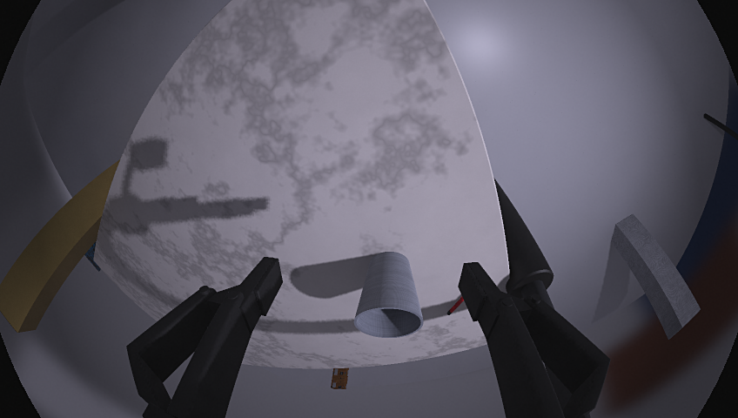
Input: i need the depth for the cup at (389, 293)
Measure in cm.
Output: 25.4
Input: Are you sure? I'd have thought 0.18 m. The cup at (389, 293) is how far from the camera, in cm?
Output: 25.4
